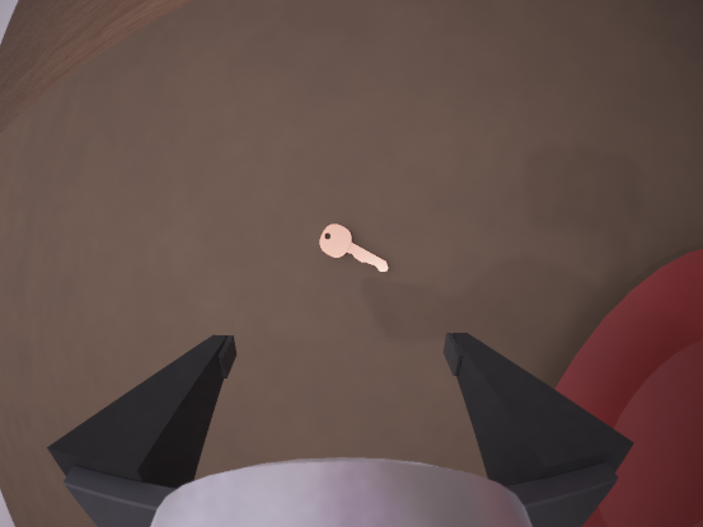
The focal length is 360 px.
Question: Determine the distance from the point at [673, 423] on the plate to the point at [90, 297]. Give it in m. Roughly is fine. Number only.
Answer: 0.49

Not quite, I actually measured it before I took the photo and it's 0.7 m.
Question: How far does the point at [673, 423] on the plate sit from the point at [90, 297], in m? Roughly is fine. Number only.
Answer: 0.7

